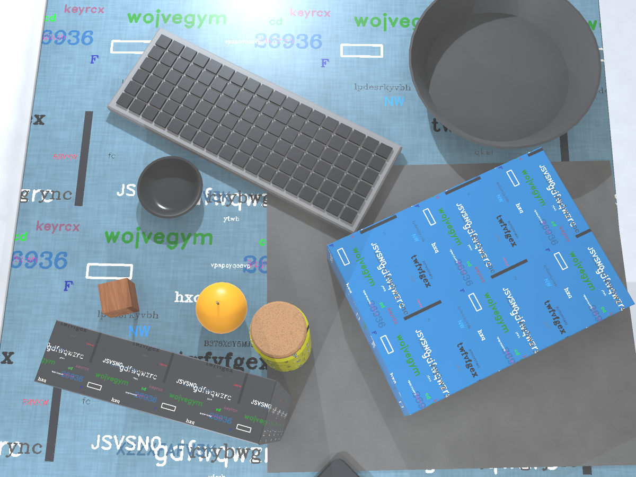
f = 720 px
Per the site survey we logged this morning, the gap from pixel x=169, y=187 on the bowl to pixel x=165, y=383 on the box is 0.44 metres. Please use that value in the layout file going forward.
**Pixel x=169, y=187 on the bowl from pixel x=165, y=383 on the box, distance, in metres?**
0.44 metres

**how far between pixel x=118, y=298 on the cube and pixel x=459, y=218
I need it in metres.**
about 0.46 metres

